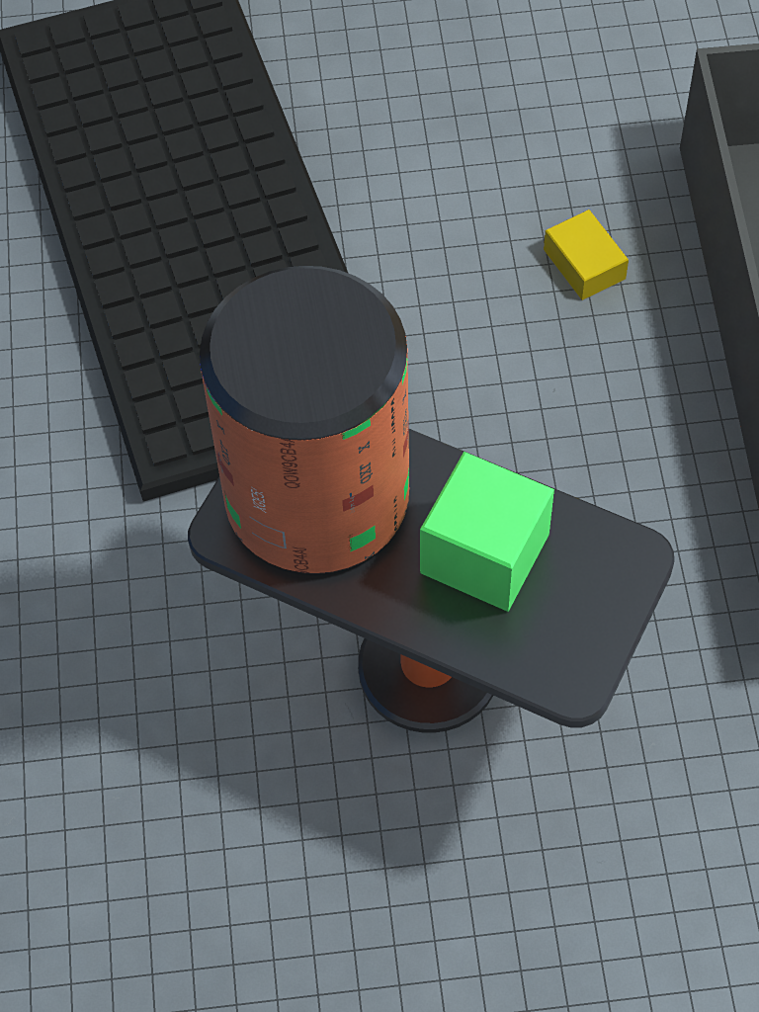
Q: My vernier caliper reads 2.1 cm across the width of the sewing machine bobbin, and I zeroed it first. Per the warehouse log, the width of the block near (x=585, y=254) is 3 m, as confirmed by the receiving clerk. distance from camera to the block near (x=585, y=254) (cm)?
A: 98.5 cm.
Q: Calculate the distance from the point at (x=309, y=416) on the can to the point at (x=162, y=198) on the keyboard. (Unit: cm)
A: 34.9 cm.
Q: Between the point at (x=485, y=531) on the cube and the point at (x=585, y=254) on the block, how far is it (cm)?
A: 27.6 cm.
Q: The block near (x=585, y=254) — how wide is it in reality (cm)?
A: 3 m can't be right. It looks like about 3 cm.
